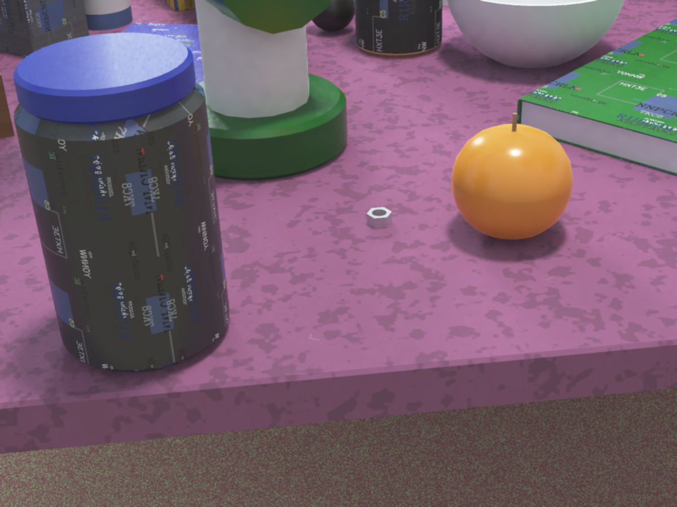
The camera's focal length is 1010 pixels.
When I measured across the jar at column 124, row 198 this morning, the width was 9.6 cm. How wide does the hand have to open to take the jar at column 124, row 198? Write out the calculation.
Physical size = 9.6 cm (as stated)
No estimate is needed, so the answer is 9.6 cm.
